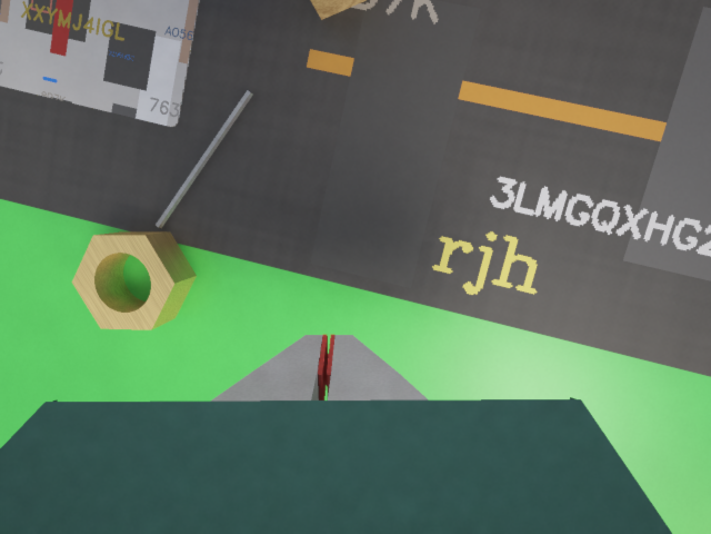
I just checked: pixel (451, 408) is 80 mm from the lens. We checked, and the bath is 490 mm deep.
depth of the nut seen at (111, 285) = 175 mm
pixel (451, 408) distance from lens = 80 mm
